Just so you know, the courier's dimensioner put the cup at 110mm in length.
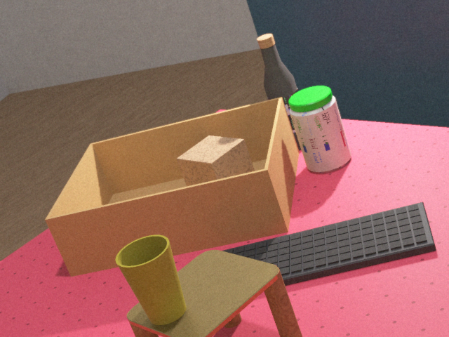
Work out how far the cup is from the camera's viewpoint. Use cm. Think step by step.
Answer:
Real span ≈ 11.0 cm, as given
Edge pixels: (135, 240), (180, 316)
Apparent span = √((180 − 135)² + (316 − 240)²) = 88 px
Focal length ≈ 920 px
Distance from the camera = focal length × real span / apparent span = 920 × 11.0 / 88 = 115.0 cm
